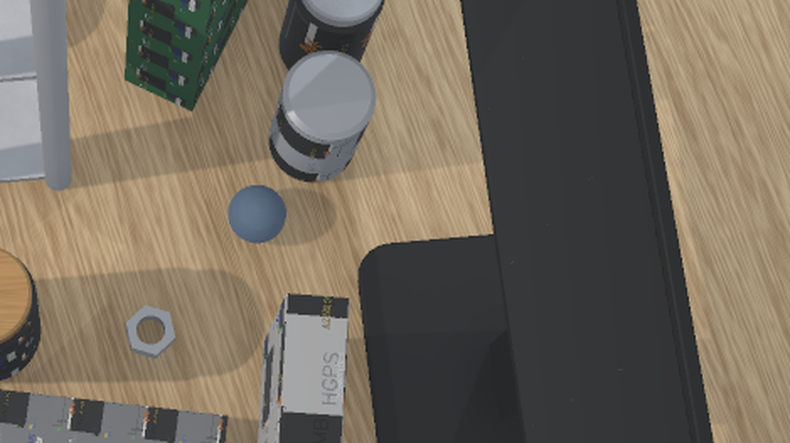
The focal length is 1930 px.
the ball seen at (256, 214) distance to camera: 1.39 meters.
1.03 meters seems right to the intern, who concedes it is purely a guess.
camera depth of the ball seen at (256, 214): 1.39 meters.
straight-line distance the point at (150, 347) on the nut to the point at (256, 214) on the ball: 0.12 meters.
